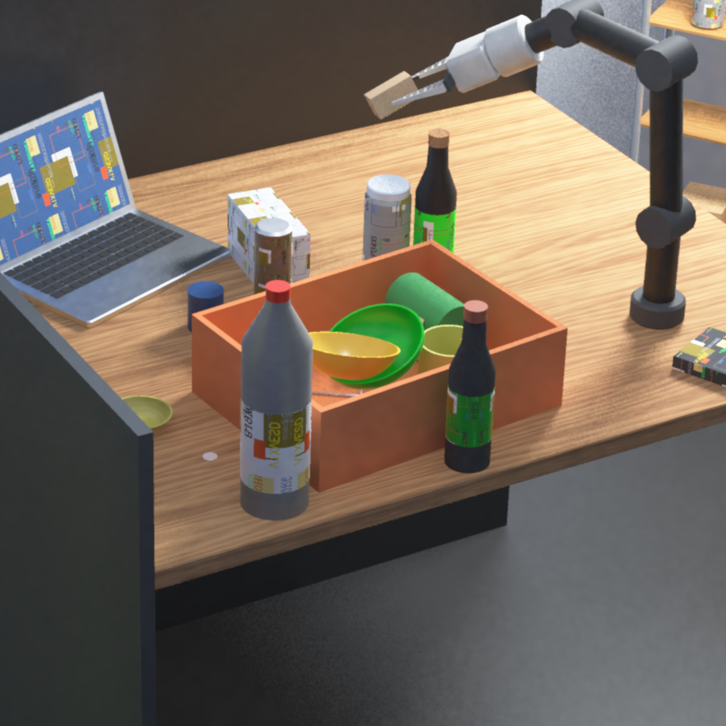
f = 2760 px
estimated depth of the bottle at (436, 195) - 12.9 feet
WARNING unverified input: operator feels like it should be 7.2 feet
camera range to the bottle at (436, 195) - 12.9 feet
